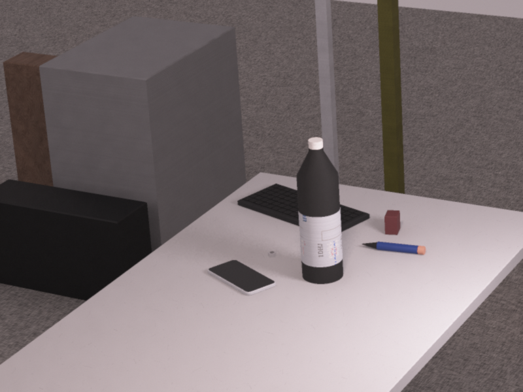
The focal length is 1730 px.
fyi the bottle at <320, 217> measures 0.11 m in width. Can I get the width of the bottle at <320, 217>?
0.11 m.

